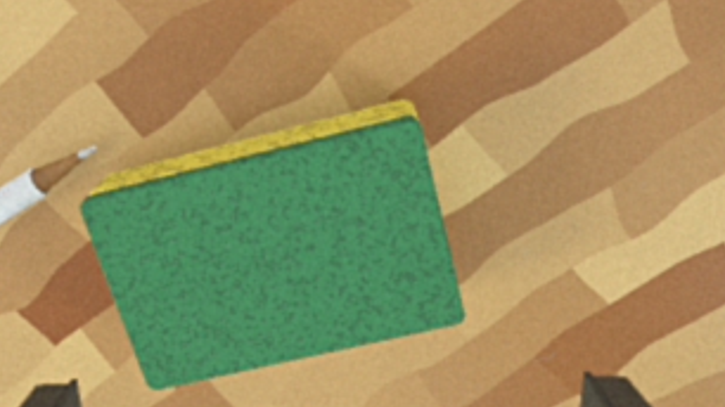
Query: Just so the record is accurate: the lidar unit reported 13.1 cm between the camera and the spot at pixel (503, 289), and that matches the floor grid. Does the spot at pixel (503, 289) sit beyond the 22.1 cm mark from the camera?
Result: Nope
